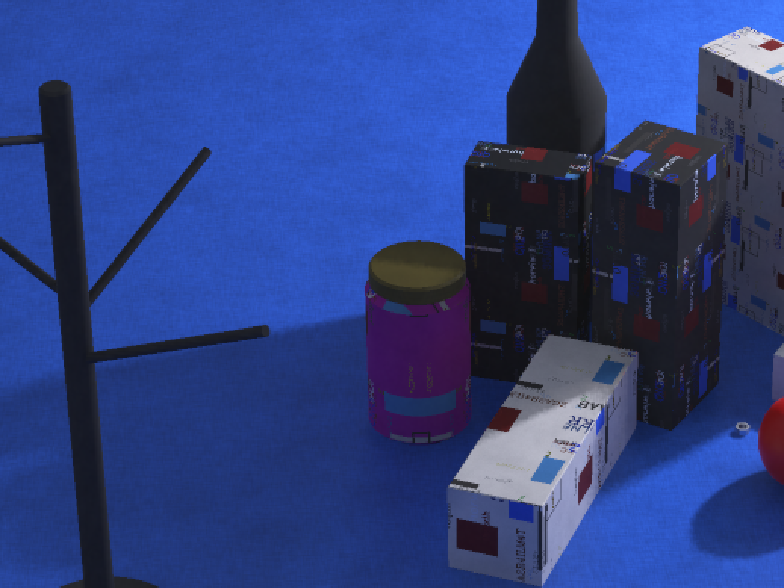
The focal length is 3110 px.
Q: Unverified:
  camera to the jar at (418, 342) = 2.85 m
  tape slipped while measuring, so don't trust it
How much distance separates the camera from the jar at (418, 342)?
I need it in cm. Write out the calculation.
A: True size ≈ 7.5 cm
Opposite edges: (367, 343), (469, 343)
Size in the image = 469 - 367 = 102 px
Distance = focal length × true size / size in the image = 3110 × 7.5 / 102 = 228.7 cm
